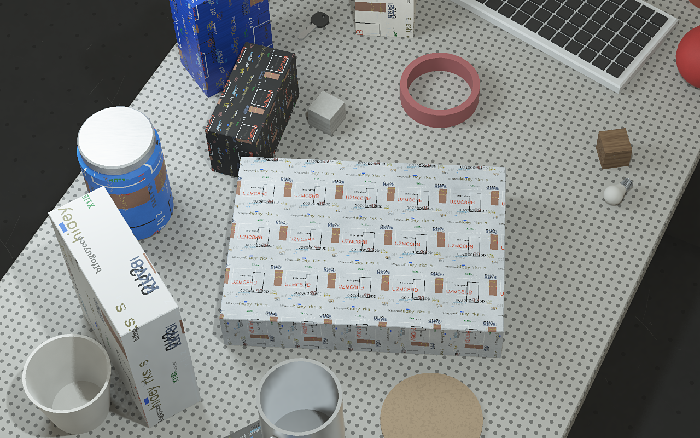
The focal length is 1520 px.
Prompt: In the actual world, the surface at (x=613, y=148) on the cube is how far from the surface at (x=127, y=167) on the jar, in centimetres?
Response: 54 cm

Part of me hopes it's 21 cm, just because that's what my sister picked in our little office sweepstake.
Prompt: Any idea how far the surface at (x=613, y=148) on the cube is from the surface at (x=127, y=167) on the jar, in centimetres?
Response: 54 cm

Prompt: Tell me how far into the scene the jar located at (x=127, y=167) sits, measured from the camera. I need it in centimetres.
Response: 156 cm

